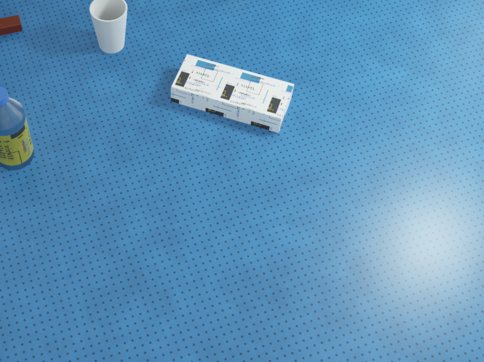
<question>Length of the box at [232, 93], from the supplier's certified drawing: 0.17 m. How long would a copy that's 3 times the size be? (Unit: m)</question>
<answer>0.51 m</answer>
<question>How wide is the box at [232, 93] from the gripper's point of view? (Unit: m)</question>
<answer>Roughly 0.08 m</answer>
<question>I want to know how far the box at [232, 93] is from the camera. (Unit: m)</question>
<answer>Roughly 1.12 m</answer>
